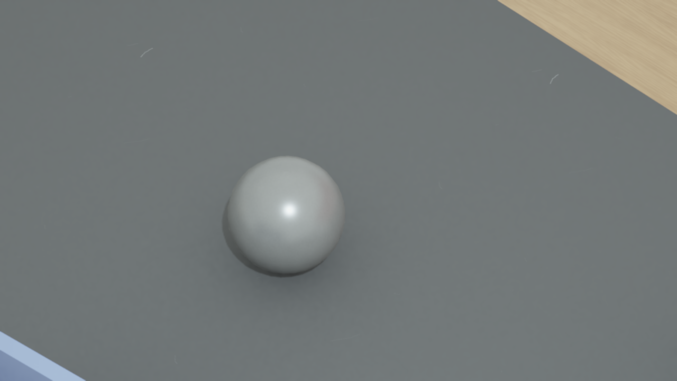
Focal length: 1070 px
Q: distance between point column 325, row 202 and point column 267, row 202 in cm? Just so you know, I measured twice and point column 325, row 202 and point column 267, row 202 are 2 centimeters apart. 2 centimeters
